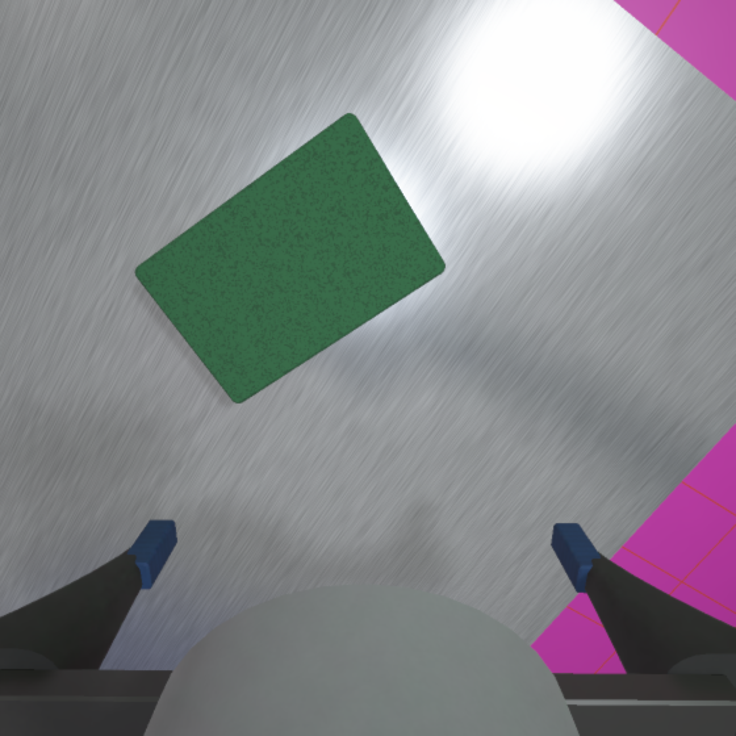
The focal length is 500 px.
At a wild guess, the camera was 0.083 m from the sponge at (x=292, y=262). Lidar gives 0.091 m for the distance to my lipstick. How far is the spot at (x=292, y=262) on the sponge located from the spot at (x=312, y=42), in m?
0.079
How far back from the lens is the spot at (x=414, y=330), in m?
0.207
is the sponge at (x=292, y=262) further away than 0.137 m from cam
yes
